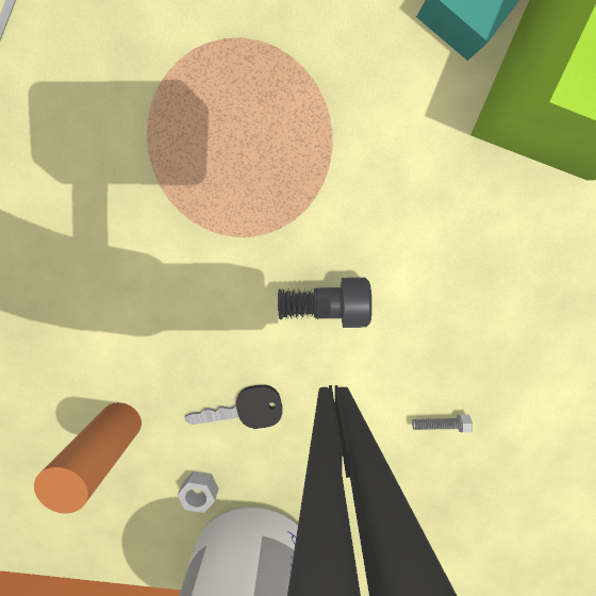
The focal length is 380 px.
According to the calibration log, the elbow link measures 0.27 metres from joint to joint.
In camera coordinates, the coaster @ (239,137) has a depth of 0.18 metres.
